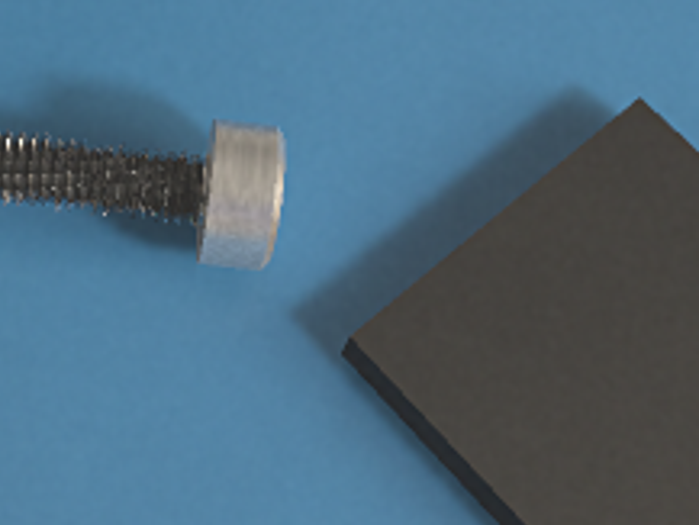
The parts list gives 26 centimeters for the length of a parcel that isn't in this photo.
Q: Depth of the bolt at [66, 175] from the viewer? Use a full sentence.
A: Seen from the camera, the bolt at [66, 175] lies at a depth of 29.8 centimeters.
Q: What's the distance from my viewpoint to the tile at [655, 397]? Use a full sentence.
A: Relative to the camera, the tile at [655, 397] sits at a depth of 31.4 centimeters.
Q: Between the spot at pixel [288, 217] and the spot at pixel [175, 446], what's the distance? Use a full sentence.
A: The segment joining the spot at pixel [288, 217] and the spot at pixel [175, 446] has a length of 5.7 centimeters.
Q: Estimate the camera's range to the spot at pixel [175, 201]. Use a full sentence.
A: Seen from the camera, the spot at pixel [175, 201] lies at a depth of 30.3 centimeters.
